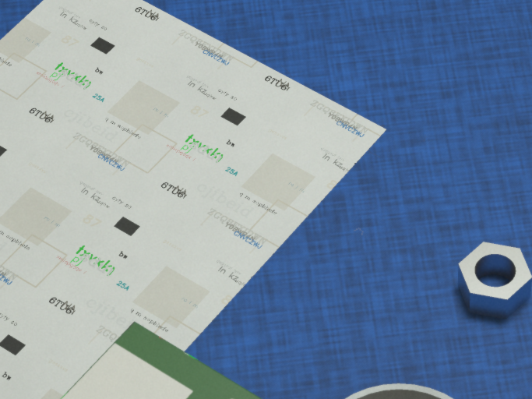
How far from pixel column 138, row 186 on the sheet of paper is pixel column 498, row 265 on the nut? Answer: 19.3cm
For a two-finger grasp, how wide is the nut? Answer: 3.6cm
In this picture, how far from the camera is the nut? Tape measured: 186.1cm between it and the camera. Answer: 186.1cm
